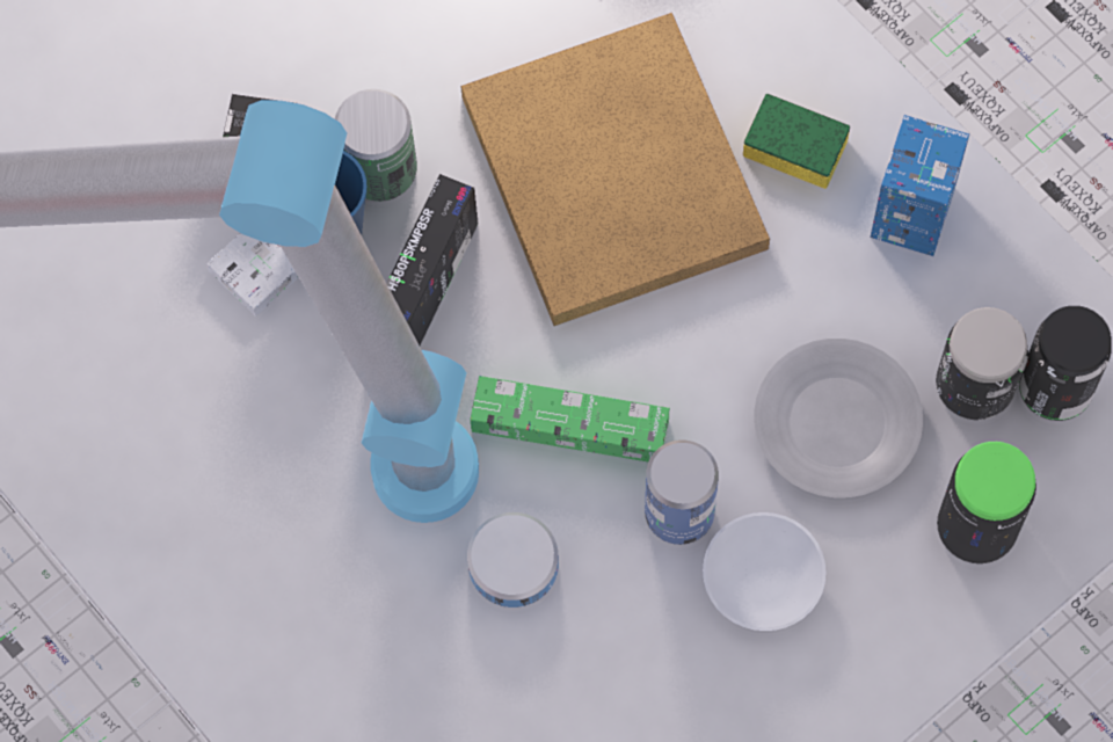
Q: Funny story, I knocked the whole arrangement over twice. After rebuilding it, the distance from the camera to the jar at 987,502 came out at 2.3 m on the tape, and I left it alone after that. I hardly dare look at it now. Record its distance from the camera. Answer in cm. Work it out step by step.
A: Distance ≈ 230.0 cm (as stated)
So the depth is 230.0 cm.
